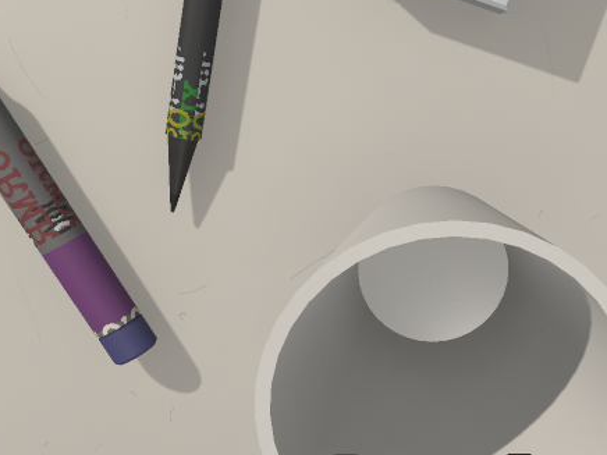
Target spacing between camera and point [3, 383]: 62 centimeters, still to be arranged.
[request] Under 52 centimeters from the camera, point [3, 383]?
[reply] yep
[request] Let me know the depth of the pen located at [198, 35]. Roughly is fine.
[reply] roughly 22 centimeters
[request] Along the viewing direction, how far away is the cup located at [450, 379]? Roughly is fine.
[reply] roughly 22 centimeters
